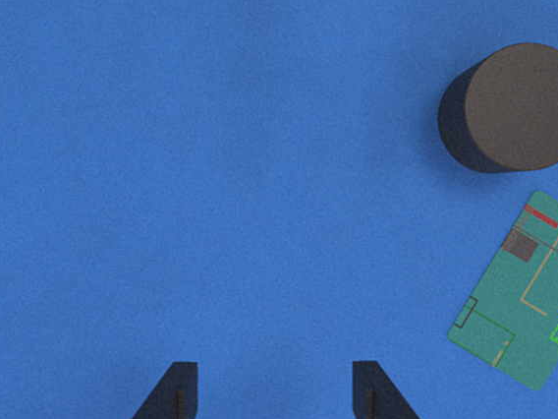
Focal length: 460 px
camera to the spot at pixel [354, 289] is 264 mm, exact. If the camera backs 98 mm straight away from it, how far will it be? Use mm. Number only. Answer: 362
